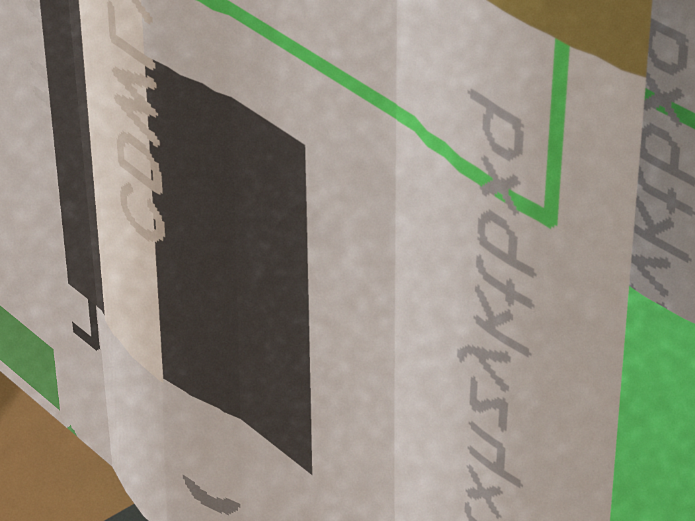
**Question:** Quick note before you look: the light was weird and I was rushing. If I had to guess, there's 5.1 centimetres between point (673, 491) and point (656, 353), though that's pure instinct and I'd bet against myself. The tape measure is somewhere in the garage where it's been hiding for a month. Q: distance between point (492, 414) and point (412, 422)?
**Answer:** About 2.6 centimetres.

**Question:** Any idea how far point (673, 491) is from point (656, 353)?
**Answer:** About 4.4 centimetres.

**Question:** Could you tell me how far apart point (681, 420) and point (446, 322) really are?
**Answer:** About 27.3 centimetres.

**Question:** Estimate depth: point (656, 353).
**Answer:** About 59.6 centimetres.

